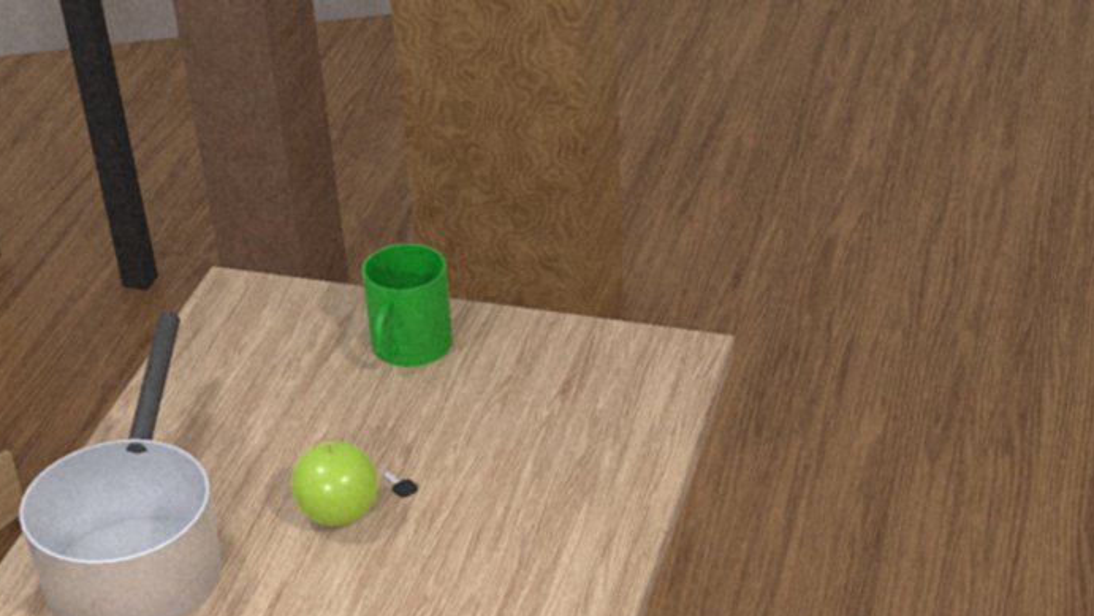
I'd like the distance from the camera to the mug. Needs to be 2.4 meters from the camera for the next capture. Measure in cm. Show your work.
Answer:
Physical span: about 8.4 cm
Edge pixels: (367, 309), (448, 301)
Apparent span = sqrt((448 - 367)^2 + (309 - 301)^2) = 81 px
Focal length: about 1980 px
Depth = focal length * physical span / apparent span = 1980 * 8.4 / 81 = 205.3 cm
